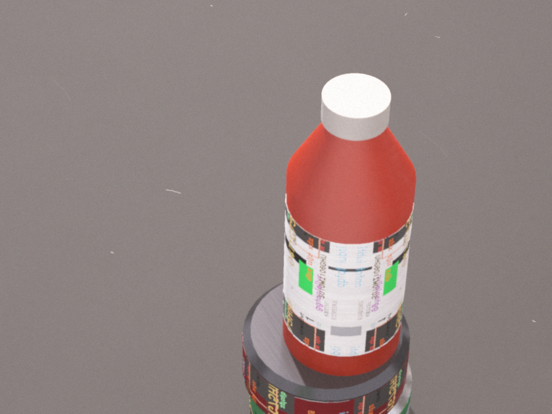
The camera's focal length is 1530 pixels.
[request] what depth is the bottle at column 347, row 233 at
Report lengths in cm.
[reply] around 68 centimetres
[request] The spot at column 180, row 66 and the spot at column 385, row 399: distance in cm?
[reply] around 35.3 centimetres
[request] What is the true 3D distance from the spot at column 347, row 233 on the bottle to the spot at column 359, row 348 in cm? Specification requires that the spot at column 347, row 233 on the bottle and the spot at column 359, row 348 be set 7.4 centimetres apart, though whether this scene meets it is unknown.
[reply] around 8 centimetres
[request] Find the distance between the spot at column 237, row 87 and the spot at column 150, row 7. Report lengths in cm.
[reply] around 10.7 centimetres
